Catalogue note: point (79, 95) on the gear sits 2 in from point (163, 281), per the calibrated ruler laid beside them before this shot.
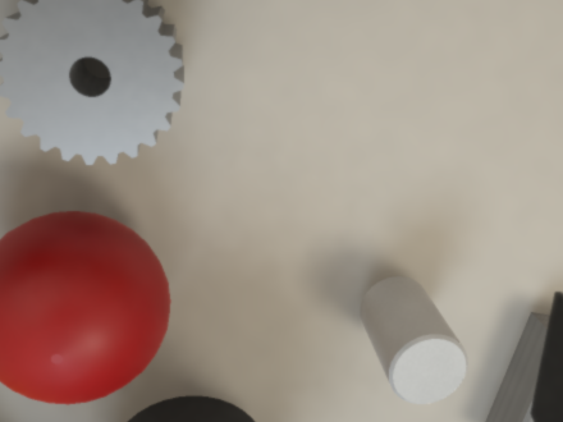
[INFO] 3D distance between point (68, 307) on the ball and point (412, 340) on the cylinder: 3.5 in
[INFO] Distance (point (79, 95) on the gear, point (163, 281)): 2 in
